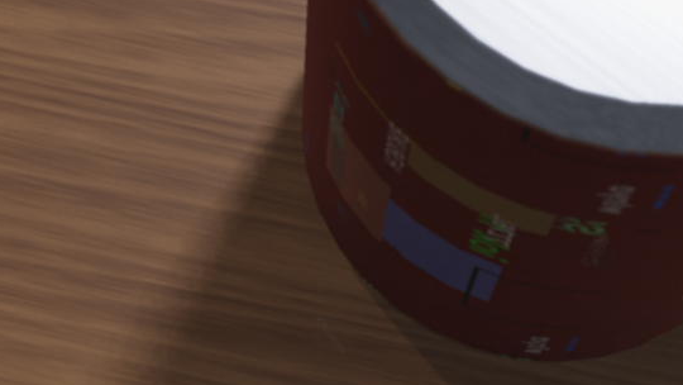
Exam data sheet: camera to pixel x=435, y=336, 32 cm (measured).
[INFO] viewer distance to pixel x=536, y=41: 22 cm
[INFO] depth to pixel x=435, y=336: 32 cm
